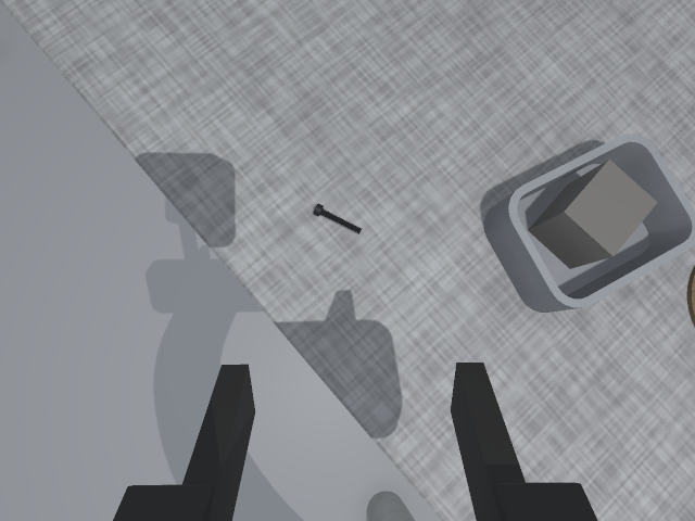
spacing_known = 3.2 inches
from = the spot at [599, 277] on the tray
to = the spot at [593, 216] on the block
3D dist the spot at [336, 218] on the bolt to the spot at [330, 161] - 2.1 inches.
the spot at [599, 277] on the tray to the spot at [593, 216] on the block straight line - 3.2 inches.
